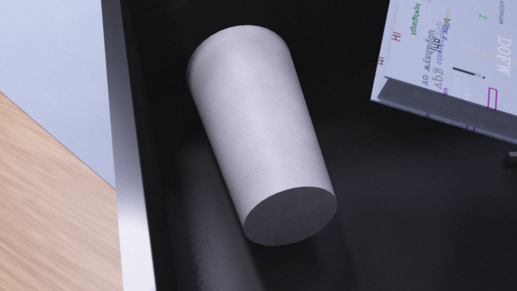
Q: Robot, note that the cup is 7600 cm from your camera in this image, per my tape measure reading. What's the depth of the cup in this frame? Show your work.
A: 7600 cm can't be right, so I'll go by the picture.
Actual size ≈ 5.3 cm
Edge pixels: (213, 151), (310, 118)
Size in pixels = √((310 − 213)² + (151 − 118)²) = 102 px
Focal length ≈ 520 px
Depth = focal length × actual size ÷ size in pixels = 520 × 5.3 ÷ 102 = 27.0 cm
